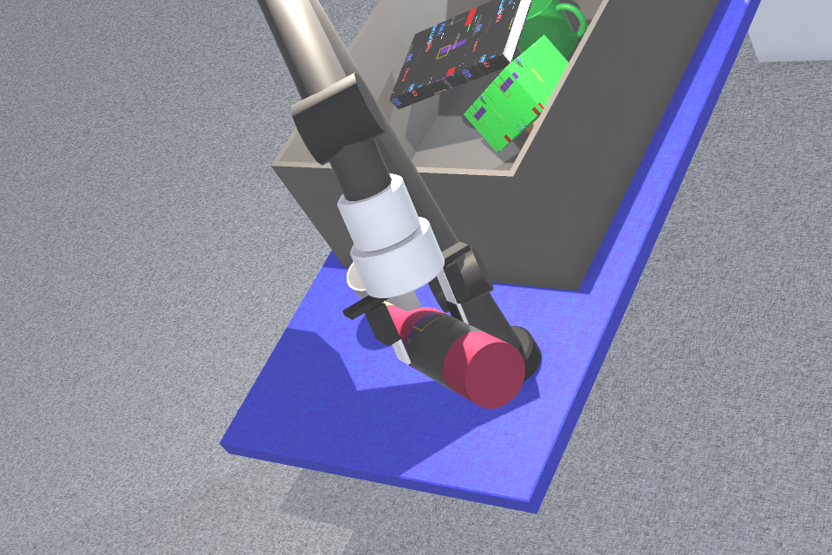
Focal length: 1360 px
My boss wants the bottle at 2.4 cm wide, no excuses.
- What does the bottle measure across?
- About 5.7 cm across.
